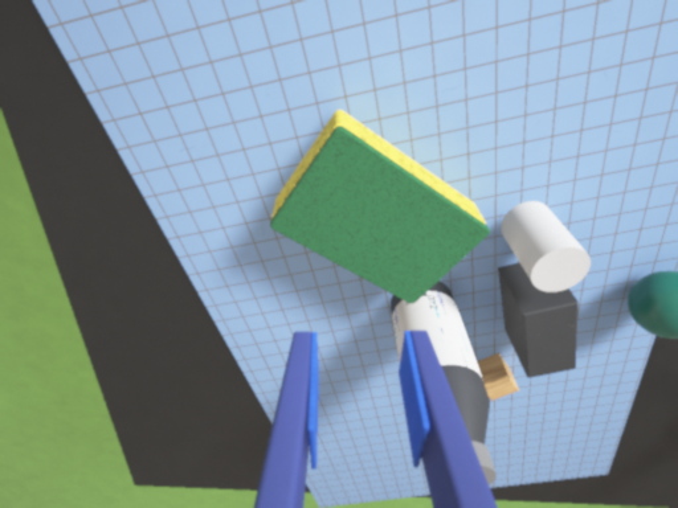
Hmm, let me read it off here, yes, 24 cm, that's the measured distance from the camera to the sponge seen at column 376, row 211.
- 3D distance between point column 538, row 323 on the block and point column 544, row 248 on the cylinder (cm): 6.1
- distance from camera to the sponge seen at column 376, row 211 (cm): 24
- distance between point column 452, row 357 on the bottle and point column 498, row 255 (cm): 9.4
